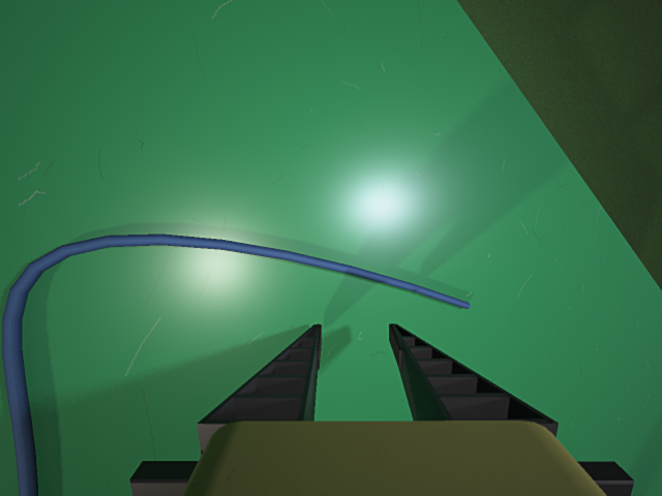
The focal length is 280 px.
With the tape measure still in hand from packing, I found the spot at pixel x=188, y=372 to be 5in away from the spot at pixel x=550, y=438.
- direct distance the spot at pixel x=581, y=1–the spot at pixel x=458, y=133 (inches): 94
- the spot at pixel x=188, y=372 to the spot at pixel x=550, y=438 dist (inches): 5
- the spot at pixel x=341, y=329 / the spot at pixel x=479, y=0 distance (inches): 70
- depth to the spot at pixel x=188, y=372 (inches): 5
